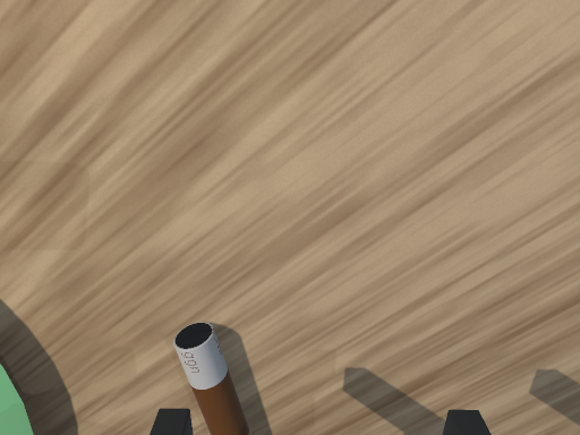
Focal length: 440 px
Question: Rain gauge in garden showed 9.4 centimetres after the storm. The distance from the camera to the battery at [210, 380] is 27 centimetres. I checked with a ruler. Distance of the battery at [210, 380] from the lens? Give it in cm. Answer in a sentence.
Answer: The camera is 27 cm from the battery at [210, 380].

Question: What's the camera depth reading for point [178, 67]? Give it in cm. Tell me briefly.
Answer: Depth: 21.4 cm.

